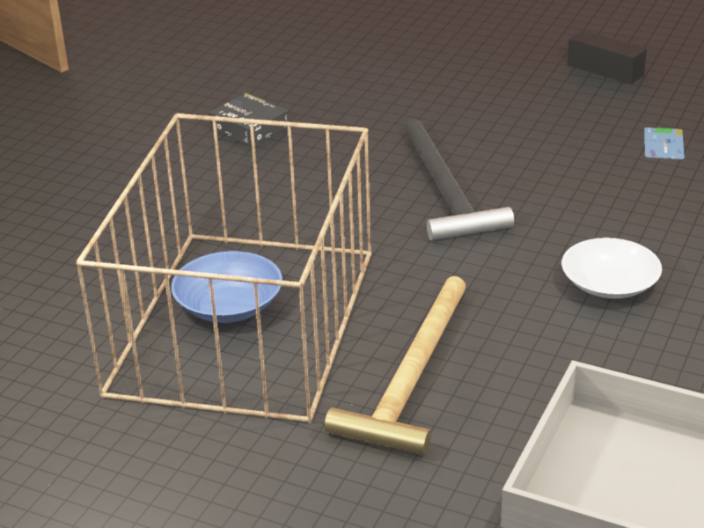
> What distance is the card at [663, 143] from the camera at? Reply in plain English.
The card at [663, 143] is at a depth of 1.94 metres.
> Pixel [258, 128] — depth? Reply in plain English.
In camera coordinates, pixel [258, 128] has a depth of 1.96 metres.
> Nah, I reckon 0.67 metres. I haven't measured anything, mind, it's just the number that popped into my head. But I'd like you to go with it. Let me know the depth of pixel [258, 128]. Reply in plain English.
Relative to the camera, pixel [258, 128] sits at a depth of 1.96 metres.
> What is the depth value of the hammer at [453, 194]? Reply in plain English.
In camera coordinates, the hammer at [453, 194] has a depth of 1.8 metres.
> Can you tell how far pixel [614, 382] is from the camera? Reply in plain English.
The camera is separated from pixel [614, 382] by 1.44 metres.
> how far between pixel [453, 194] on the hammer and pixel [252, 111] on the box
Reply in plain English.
The Euclidean distance from pixel [453, 194] on the hammer to pixel [252, 111] on the box measures 0.37 metres.
